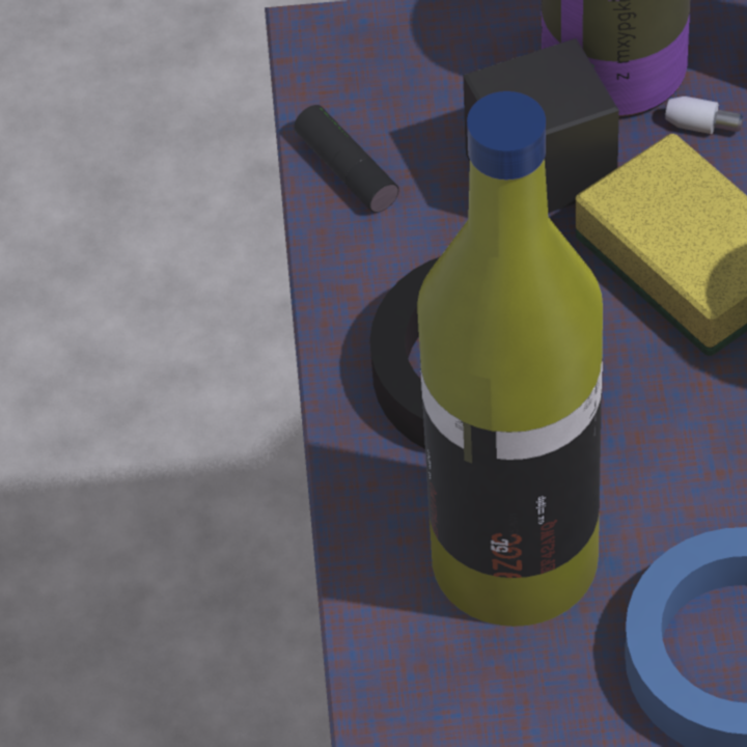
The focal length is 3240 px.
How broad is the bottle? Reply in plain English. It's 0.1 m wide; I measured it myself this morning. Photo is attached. 0.1 m wide.
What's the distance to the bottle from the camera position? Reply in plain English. That's 1.77 m.
